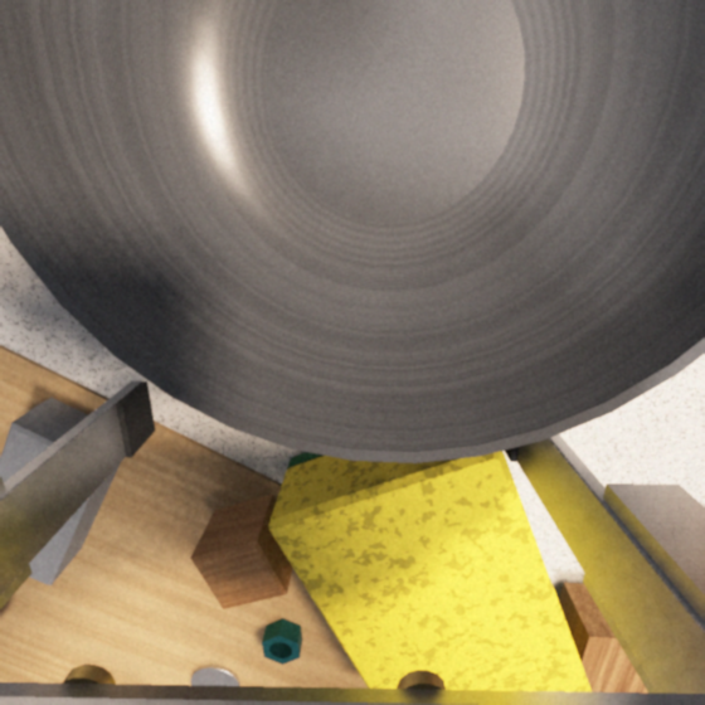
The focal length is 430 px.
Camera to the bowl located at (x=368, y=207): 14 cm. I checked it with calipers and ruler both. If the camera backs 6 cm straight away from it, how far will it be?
20 cm.
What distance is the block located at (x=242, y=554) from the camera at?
Roughly 16.2 cm.
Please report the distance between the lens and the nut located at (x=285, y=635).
Roughly 20.6 cm.
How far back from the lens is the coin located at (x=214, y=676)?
Roughly 22.9 cm.
